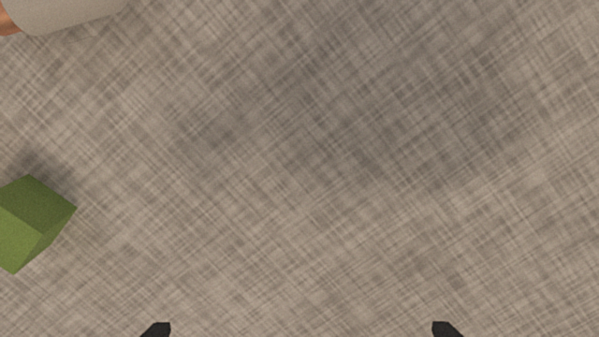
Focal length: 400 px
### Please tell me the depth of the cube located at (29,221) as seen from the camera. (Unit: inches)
6.2 inches

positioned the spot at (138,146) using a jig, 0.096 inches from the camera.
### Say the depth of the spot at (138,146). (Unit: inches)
About 6.8 inches, going by the photo. Is 0.096 inches a typo?

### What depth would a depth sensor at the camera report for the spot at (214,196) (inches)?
7 inches

